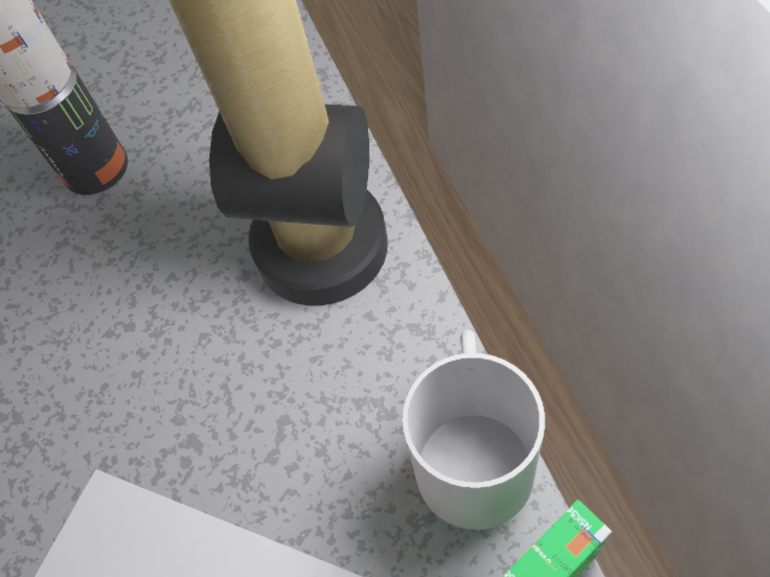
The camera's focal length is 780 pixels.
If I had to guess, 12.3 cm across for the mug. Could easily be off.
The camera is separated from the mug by 59 cm.
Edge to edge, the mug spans 11 cm.
